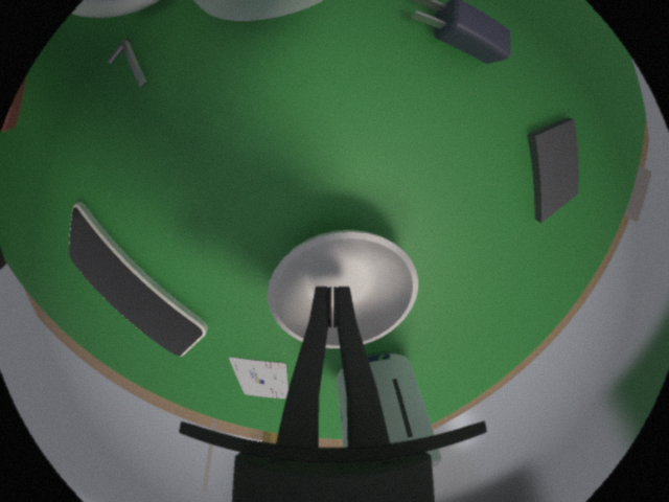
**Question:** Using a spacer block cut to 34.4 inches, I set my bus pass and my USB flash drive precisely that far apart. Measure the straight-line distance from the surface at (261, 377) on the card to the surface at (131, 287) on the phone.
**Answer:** Roughly 5.8 inches.

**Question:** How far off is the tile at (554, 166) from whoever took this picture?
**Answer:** Roughly 3.8 inches.

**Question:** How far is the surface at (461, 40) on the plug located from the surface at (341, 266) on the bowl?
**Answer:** Roughly 5.6 inches.

